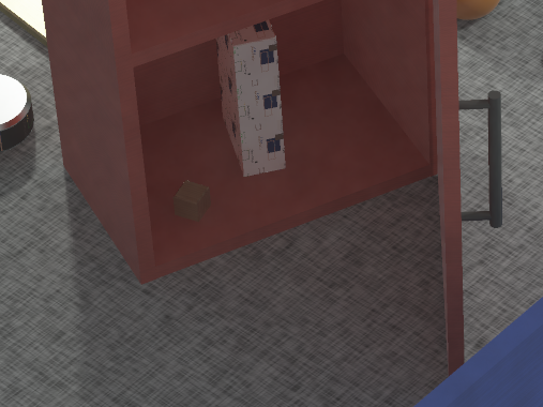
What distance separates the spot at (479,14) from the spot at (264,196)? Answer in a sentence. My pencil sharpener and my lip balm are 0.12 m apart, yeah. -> The distance from the spot at (479,14) to the spot at (264,196) is 0.32 m.
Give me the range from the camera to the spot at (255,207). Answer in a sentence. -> The distance between the lens and the spot at (255,207) is 3.15 m.
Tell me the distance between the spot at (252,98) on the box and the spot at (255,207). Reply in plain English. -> Straight-line distance, the spot at (252,98) on the box to the spot at (255,207): 0.11 m.
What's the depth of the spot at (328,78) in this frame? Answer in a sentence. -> The scene depth at the spot at (328,78) is 3.28 m.
